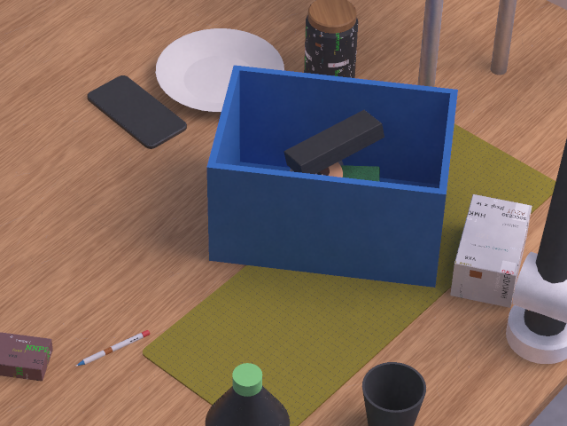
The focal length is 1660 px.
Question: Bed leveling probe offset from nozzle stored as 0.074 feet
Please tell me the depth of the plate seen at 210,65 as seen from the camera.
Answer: Roughly 8.1 feet.

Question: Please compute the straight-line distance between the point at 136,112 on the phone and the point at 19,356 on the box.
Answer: Roughly 1.6 feet.

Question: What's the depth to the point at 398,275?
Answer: Roughly 7.1 feet.

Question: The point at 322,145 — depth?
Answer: Roughly 7.1 feet.

